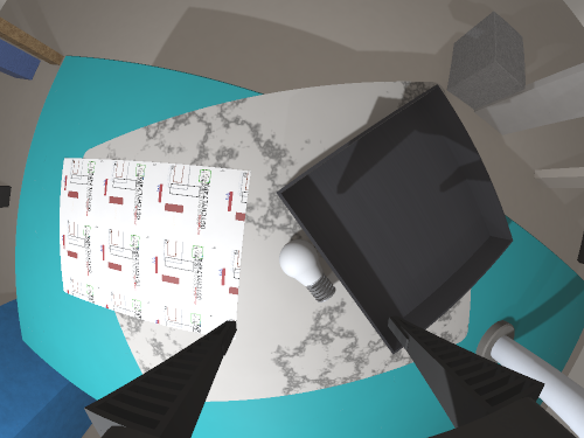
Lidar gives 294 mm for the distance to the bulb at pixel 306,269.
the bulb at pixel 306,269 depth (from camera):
294 mm.
